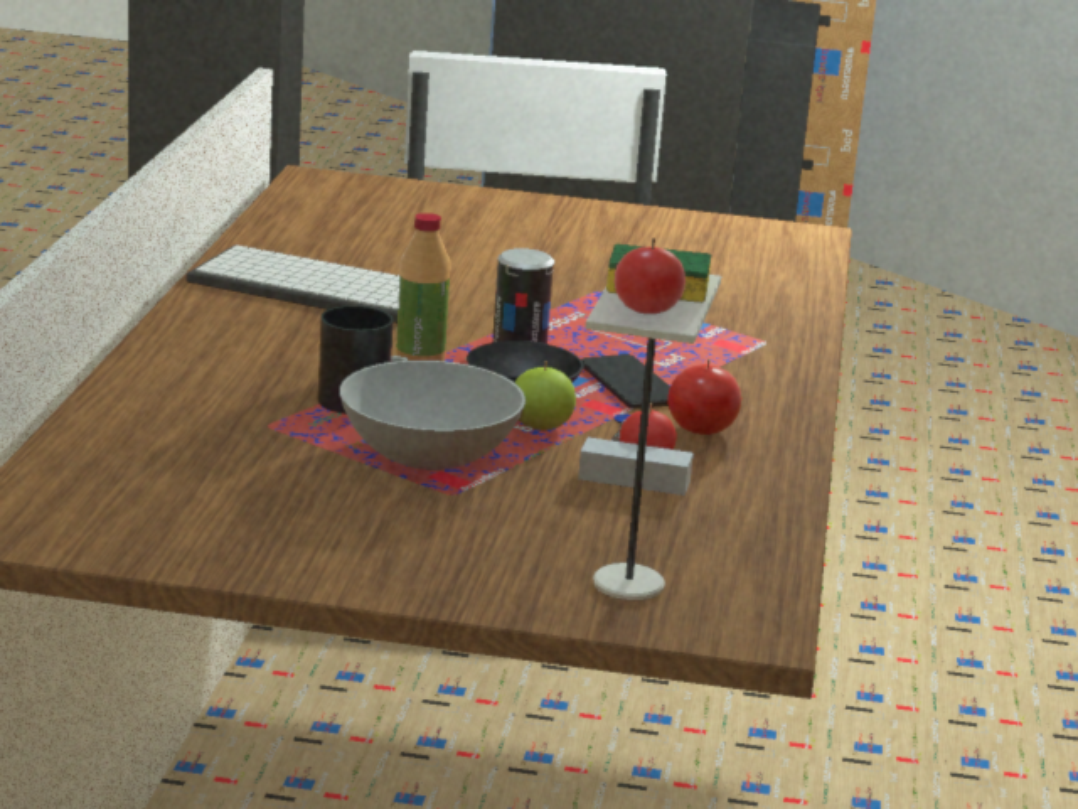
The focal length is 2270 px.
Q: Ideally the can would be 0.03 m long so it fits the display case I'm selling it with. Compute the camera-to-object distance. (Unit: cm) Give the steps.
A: Physical size ≈ 10.5 cm
Opposite edges: (520, 339), (526, 250)
Size in pixels = sqrt((526 - 520)^2 + (339 - 250)^2) = 89 px
Distance = focal length * physical size / size in pixels = 2270 * 10.5 / 89 = 267.8 cm
